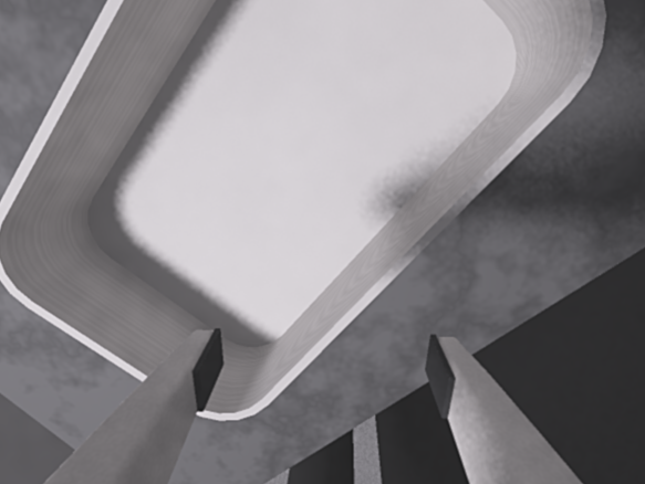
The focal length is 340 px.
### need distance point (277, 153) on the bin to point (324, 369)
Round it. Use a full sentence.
The straight-line distance between point (277, 153) on the bin and point (324, 369) is 0.15 metres.

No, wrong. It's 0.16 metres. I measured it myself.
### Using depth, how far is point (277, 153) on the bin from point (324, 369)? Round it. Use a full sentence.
Going straight from point (277, 153) on the bin to point (324, 369) covers 0.16 metres.

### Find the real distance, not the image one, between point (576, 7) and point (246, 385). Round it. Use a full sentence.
Point (576, 7) and point (246, 385) are 0.25 metres apart.

